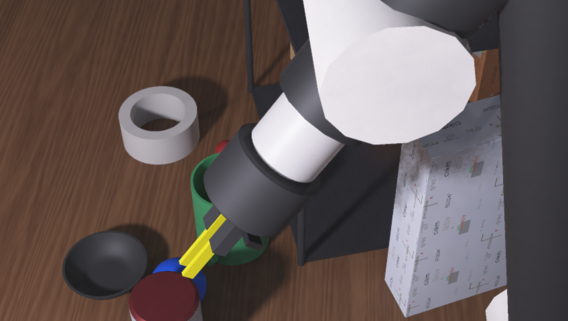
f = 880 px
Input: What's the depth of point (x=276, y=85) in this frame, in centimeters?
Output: 130.5
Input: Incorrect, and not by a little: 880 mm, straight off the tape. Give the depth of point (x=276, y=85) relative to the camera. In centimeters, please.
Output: 88
